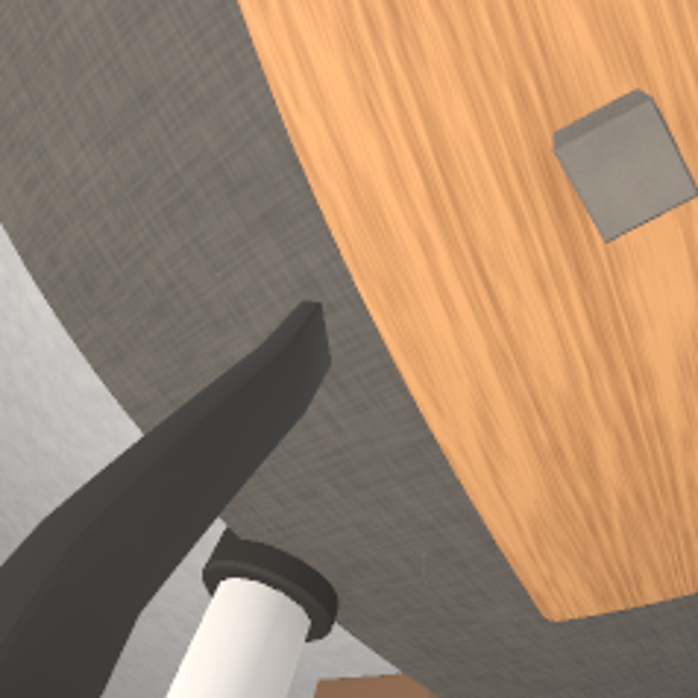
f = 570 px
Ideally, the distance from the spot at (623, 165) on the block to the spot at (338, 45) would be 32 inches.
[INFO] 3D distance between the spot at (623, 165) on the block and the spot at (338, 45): 4 inches
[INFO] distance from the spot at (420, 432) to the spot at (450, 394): 1 inch
